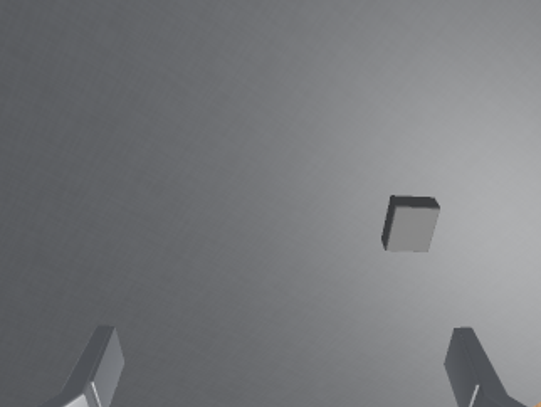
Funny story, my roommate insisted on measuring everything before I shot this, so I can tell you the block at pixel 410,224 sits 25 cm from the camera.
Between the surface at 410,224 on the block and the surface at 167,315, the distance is 16 cm.
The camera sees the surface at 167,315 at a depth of 30 cm.
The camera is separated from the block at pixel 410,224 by 25 cm.
